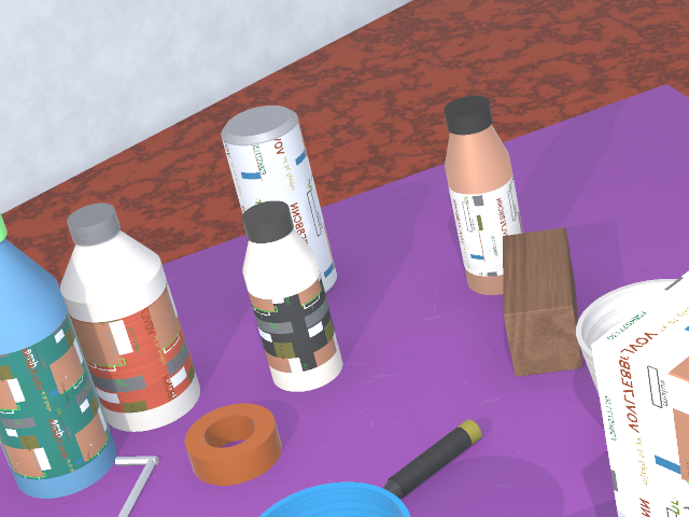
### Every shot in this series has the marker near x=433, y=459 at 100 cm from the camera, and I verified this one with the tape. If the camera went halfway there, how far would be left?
That would be 50 cm.

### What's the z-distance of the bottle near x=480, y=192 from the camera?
The camera is 113.5 cm from the bottle near x=480, y=192.

